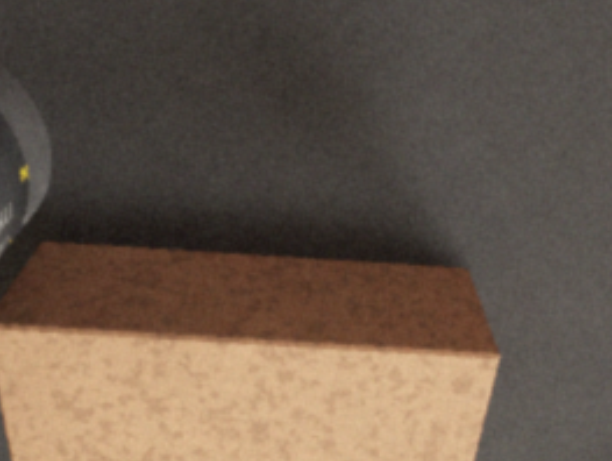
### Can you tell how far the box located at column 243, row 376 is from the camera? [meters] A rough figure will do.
0.14 meters

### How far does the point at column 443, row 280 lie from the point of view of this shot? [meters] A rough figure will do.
0.17 meters

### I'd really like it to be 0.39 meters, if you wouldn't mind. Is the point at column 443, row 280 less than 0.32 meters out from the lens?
yep

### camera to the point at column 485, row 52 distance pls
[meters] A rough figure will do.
0.15 meters

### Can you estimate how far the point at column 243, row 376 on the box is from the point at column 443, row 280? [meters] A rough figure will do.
0.05 meters

